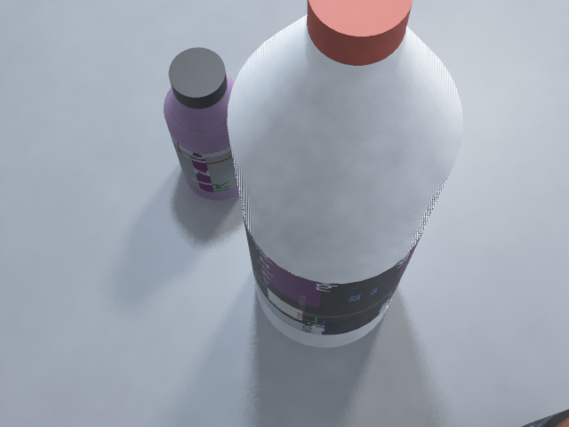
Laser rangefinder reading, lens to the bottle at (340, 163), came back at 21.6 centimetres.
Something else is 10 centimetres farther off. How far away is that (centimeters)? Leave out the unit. 31.6
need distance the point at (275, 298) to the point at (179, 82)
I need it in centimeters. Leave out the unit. 10
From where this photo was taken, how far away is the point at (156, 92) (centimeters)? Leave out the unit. 45.7
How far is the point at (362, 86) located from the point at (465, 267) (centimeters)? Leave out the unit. 24
